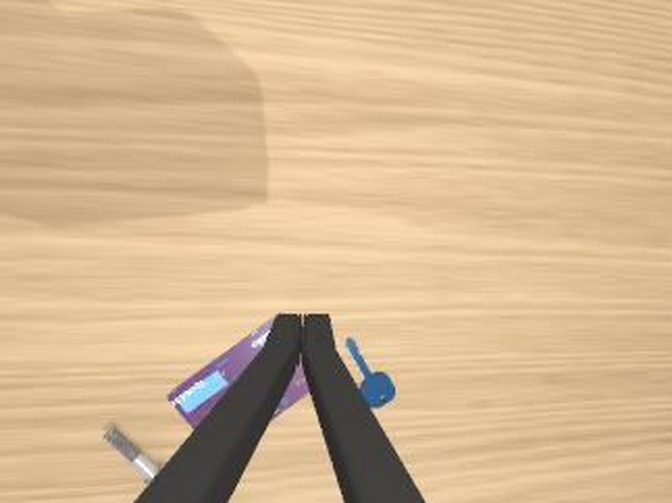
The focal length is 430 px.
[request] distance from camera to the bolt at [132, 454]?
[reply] 0.25 meters.
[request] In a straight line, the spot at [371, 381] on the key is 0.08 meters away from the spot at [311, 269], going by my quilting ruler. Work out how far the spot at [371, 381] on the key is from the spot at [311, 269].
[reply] 0.08 meters.
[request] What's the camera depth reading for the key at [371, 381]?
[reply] 0.27 meters.
